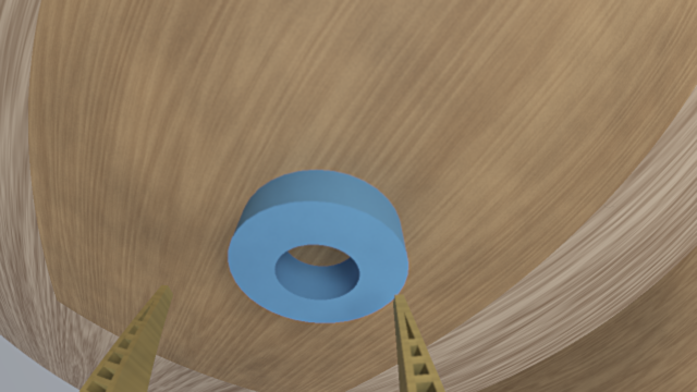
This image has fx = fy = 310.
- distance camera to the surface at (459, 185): 11.5cm
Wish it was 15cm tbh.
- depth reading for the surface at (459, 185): 11.5cm
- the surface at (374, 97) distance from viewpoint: 9.6cm
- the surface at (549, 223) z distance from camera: 12.7cm
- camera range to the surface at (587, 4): 7.2cm
